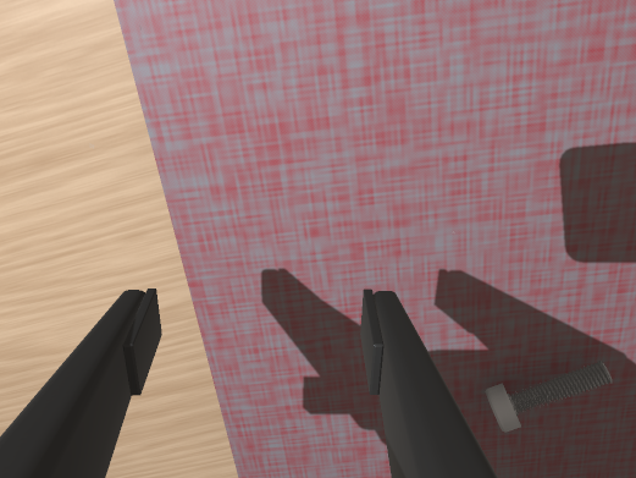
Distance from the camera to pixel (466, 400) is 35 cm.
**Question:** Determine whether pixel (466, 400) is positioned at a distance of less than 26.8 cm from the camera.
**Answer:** No.

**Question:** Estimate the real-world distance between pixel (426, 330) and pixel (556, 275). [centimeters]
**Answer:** 7.7

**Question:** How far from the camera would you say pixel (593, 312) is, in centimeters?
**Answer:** 32

